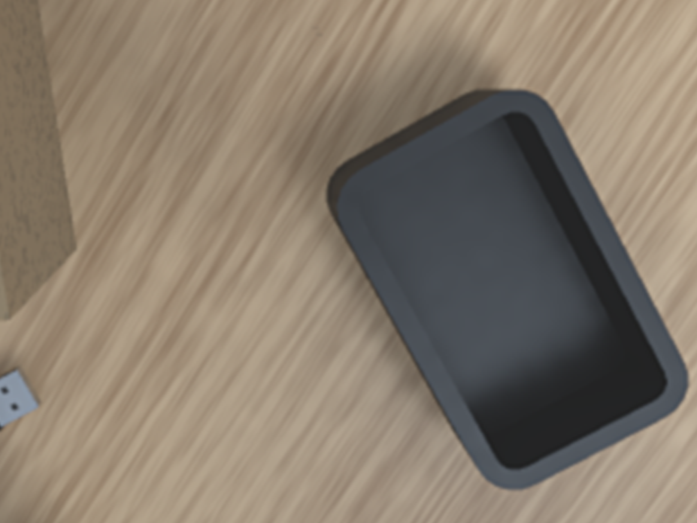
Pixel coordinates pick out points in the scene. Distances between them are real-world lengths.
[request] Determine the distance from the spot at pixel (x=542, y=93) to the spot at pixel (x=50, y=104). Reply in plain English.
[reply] roughly 127 millimeters
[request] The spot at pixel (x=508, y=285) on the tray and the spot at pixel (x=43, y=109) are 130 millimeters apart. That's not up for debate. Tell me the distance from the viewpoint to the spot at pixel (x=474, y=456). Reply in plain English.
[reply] The depth is 235 millimeters.
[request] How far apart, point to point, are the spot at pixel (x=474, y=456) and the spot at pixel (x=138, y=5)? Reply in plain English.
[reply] It comes to 142 millimeters.
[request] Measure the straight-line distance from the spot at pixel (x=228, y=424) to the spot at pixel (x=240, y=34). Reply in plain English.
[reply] It comes to 107 millimeters.
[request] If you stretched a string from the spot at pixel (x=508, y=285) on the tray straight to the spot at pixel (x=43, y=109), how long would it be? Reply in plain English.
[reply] 130 millimeters, as you mentioned.
